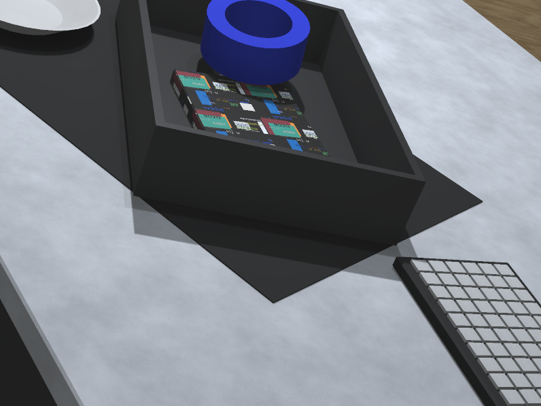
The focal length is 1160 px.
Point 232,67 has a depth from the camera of 1254 millimetres.
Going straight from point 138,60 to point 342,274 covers 299 millimetres.
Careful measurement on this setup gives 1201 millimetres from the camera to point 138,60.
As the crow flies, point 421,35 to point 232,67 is 482 millimetres.
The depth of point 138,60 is 1201 millimetres.
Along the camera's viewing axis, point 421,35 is 1708 millimetres out.
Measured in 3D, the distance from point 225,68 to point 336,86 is 155 millimetres.
